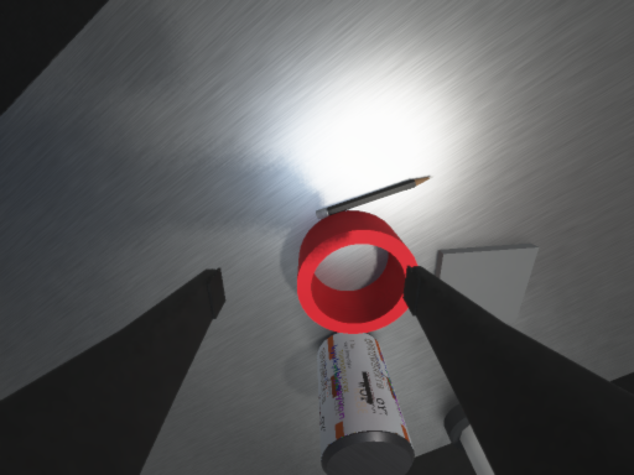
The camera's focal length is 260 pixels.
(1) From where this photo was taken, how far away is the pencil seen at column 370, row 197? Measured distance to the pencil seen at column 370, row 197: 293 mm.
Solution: 293 mm
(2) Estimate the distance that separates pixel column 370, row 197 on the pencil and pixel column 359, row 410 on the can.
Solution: 230 mm
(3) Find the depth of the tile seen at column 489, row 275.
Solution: 337 mm
